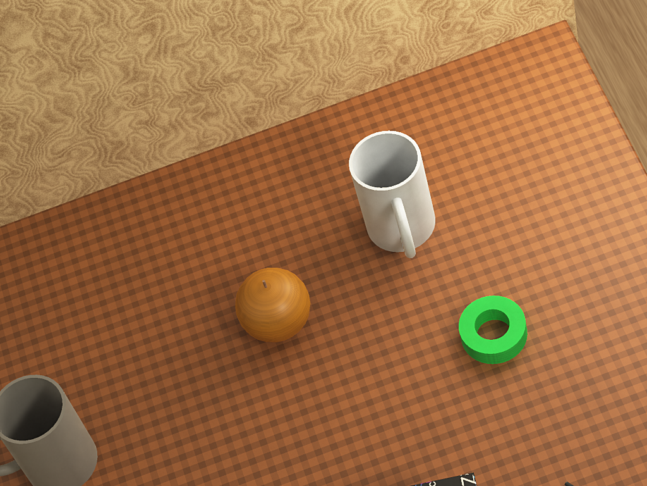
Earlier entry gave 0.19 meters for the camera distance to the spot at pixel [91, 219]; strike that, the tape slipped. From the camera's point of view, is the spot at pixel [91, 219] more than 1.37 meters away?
Yes.
